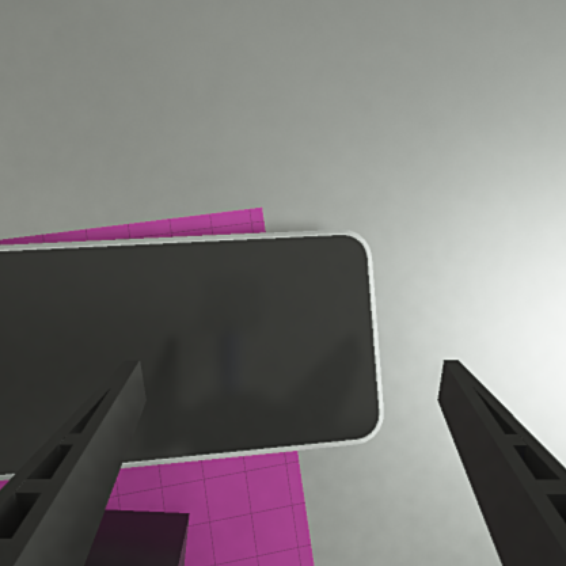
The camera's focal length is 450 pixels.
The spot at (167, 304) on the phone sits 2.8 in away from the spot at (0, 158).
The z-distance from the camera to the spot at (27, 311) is 5.2 in.
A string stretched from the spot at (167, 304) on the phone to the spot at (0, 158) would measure 2.8 in.
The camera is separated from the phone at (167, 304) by 5.4 in.
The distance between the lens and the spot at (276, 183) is 5.9 in.
